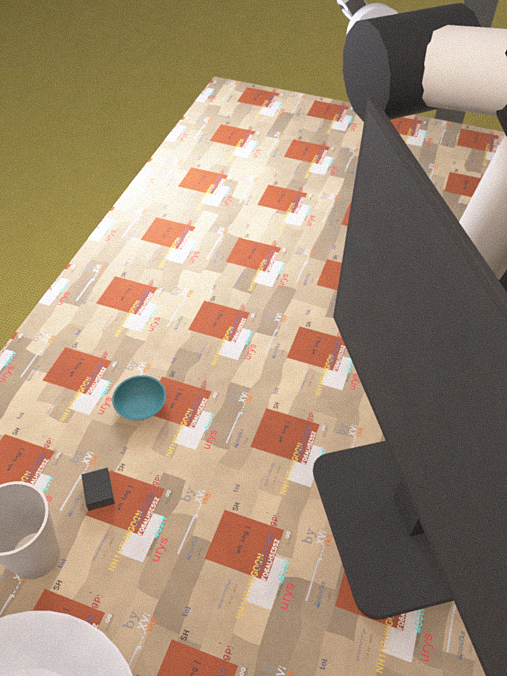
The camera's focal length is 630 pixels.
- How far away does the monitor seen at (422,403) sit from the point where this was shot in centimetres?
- 64.8 cm
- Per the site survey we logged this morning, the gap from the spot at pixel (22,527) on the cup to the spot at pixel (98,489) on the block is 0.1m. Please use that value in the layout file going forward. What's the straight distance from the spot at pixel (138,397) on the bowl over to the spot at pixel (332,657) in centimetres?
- 43.3 cm
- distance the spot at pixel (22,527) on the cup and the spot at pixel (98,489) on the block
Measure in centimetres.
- 10 cm
